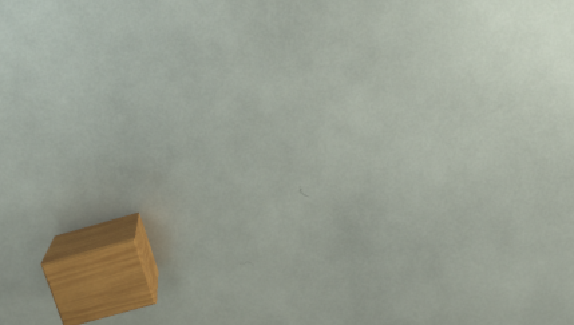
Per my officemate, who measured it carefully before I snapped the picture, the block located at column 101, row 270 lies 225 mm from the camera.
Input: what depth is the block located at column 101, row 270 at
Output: The camera is 225 mm from the block located at column 101, row 270.
